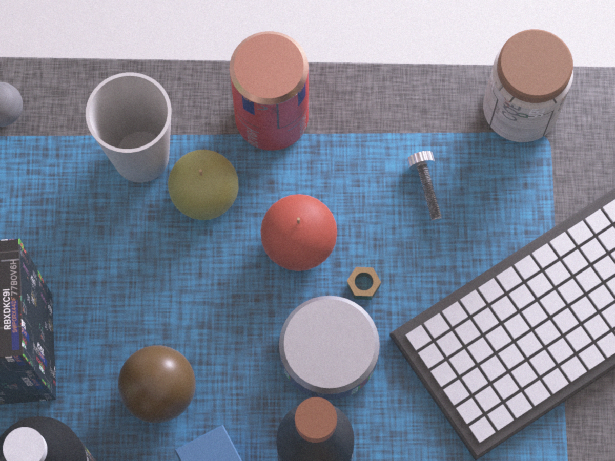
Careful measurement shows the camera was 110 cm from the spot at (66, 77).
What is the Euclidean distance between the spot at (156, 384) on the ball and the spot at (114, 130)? around 17 cm
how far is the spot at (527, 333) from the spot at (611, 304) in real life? around 6 cm
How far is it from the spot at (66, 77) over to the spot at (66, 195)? around 8 cm
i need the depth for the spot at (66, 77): 110 cm
